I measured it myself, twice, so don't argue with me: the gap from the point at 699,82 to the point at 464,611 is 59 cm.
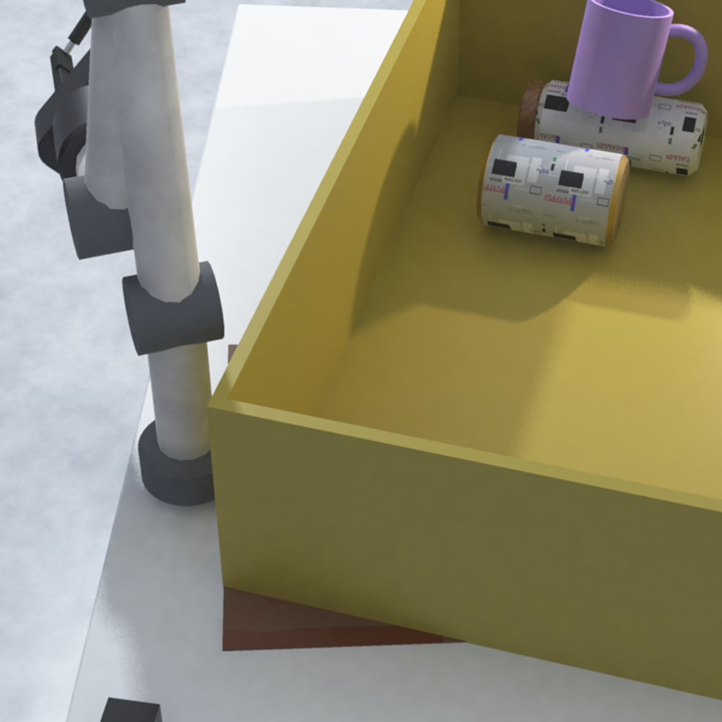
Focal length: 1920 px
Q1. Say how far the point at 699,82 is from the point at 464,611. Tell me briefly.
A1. Straight line: 59 cm.

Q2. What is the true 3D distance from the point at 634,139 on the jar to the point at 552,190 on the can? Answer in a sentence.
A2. It comes to 11.8 cm.

